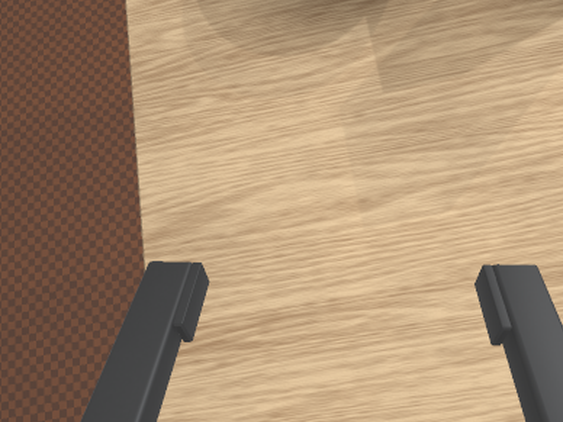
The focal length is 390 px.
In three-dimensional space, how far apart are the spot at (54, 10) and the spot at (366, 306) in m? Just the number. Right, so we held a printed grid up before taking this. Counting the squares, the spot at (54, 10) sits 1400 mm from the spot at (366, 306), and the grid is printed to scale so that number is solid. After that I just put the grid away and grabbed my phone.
1.4
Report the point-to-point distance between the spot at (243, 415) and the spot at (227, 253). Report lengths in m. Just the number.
0.082
